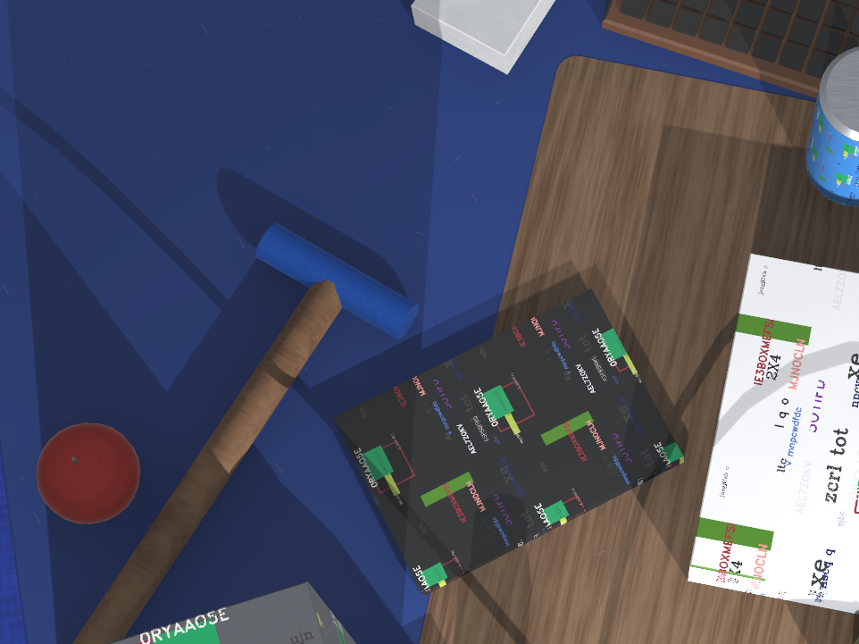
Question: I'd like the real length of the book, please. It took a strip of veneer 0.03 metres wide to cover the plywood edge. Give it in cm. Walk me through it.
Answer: Distance from the camera ~ 142.9 cm
Endpoints: (378, 507), (638, 373)
Apparent size = sqrt((638 - 378)**2 + (507 - 373)**2) = 292 px
Focal length ~ 2220 px
Physical size = distance from the camera * apparent size / focal length = 142.9 * 292 / 2220 = 18.8 cm
